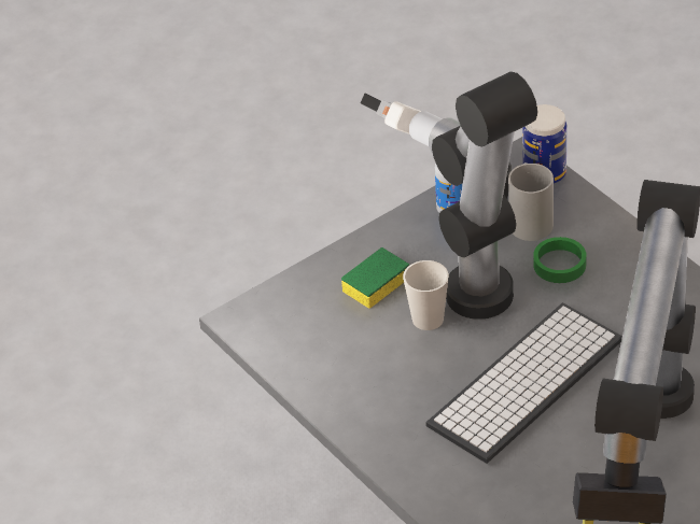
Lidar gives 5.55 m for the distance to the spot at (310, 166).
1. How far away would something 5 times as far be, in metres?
27.75 m
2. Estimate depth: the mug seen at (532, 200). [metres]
4.2 m
